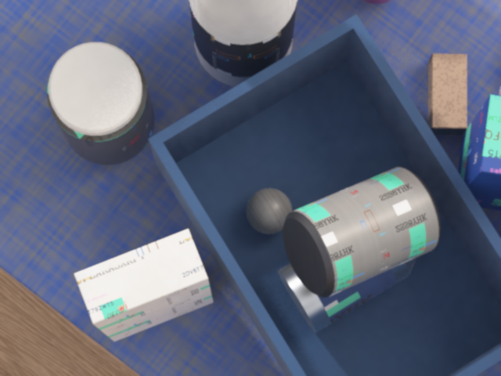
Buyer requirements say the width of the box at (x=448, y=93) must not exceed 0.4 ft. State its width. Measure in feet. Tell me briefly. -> Edge to edge, the box at (x=448, y=93) spans 0.1 ft.
